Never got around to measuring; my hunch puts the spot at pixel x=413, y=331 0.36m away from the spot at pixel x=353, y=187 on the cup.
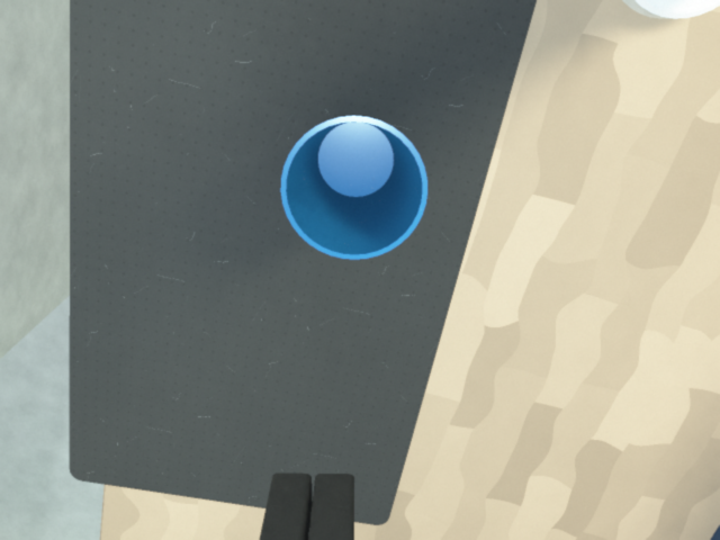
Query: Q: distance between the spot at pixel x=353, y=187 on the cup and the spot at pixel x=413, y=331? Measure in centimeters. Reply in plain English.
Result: Just about 13.2cm.
